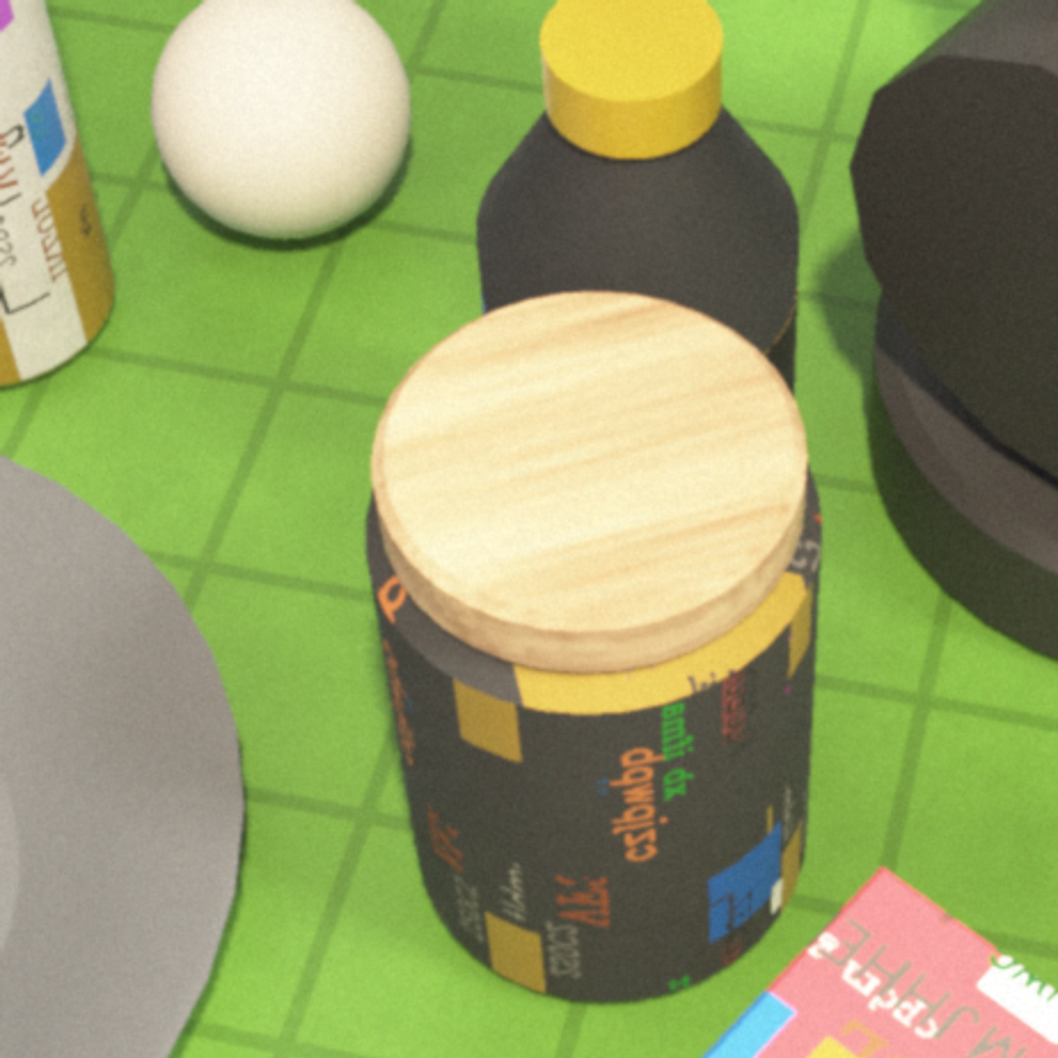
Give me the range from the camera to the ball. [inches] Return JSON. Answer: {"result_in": 23.1}
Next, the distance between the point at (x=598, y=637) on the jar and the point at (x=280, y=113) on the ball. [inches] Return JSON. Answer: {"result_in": 8.3}
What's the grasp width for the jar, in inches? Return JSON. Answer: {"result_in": 2.8}
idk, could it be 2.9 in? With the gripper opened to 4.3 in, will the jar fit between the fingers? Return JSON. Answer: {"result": true}
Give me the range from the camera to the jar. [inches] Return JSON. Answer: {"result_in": 16.5}
